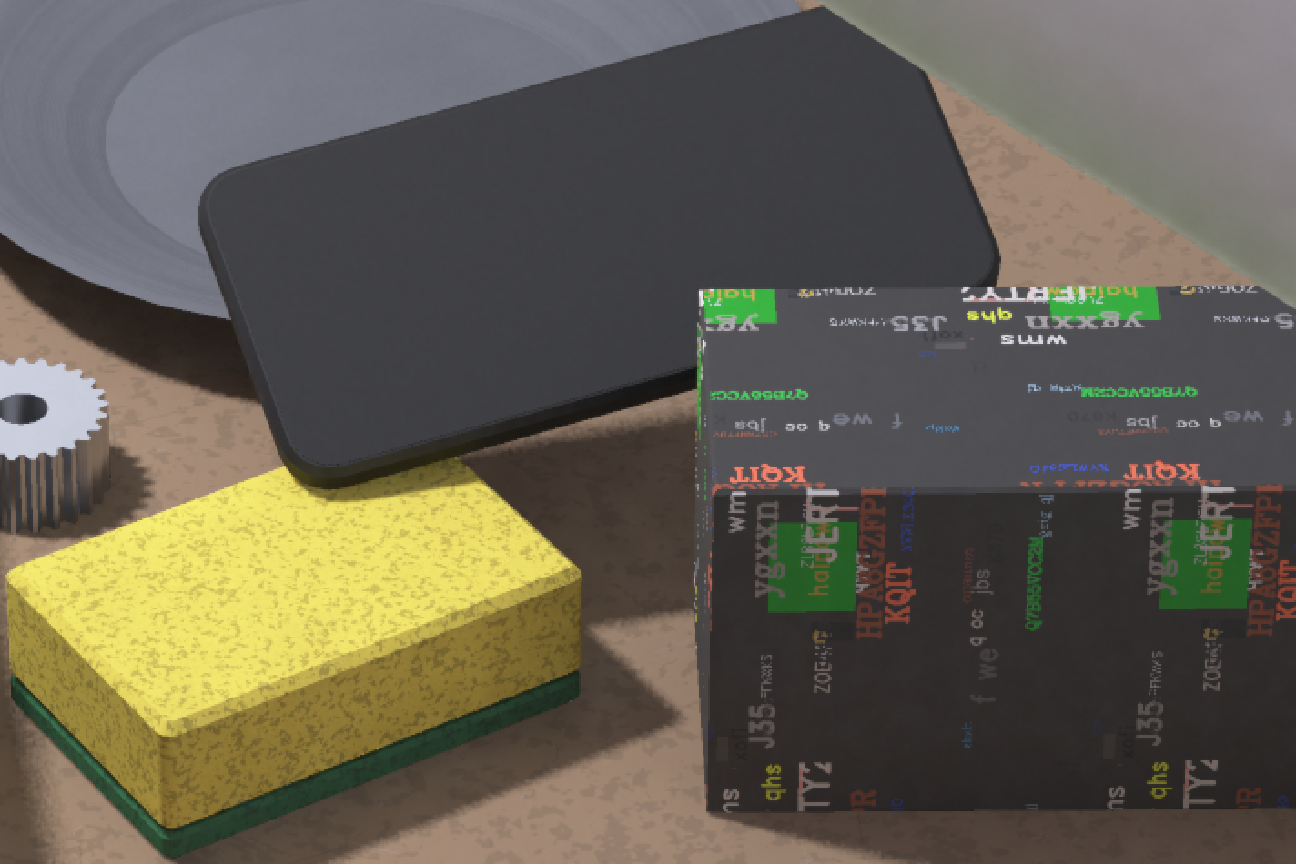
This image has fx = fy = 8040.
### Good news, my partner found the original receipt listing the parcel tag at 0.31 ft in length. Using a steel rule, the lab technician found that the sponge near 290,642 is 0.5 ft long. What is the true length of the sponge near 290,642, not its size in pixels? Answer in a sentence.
The answer is 0.5 ft.

